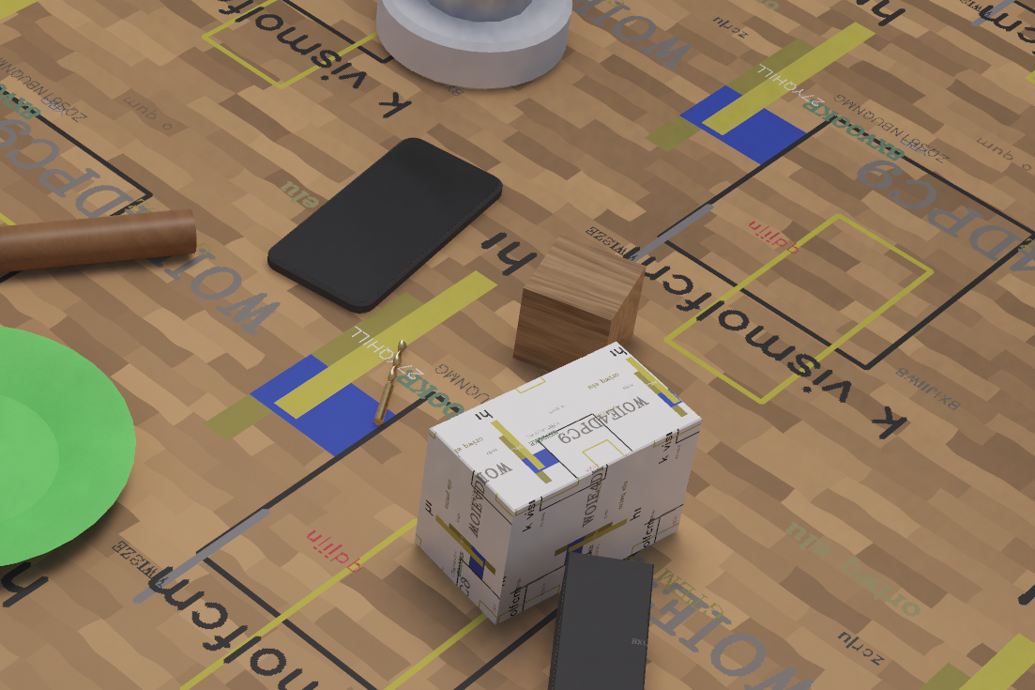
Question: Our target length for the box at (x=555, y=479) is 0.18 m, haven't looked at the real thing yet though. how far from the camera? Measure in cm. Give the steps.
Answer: Real span ≈ 15.0 cm
Endpoints: (421, 548), (690, 408)
Span in pixels = √((690 - 421)² + (548 - 408)²) = 303 px
Focal length ≈ 2730 px
Depth = focal length · real span / span in pixels = 2730 · 15.0 / 303 = 135.1 cm
